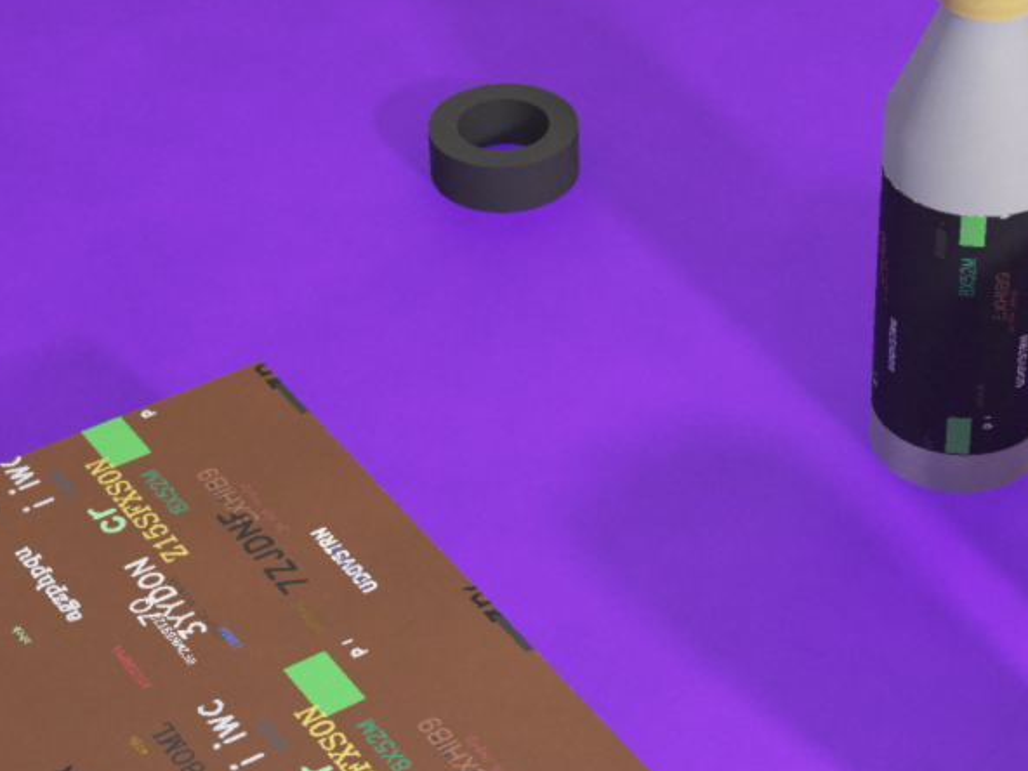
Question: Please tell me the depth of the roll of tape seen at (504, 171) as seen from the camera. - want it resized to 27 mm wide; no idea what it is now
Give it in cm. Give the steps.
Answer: Real span ≈ 5.1 cm
Edge pixels: (429, 148), (579, 148)
Span in the image = 579 - 429 = 150 px
Focal length ≈ 3070 px
Depth = focal length × real span / span in the image = 3070 × 5.1 / 150 = 104.4 cm
